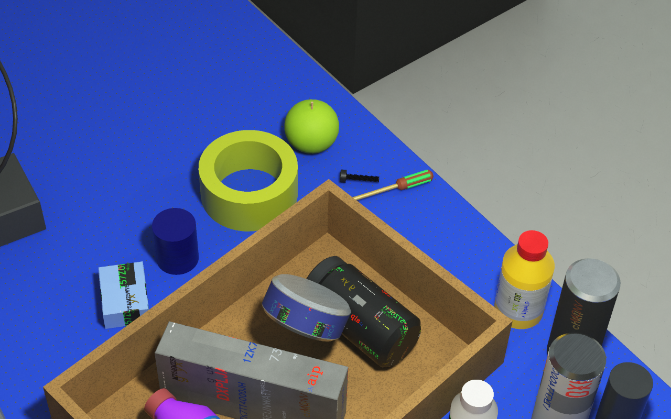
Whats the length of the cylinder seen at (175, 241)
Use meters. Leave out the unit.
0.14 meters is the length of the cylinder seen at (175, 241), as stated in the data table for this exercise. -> 0.14
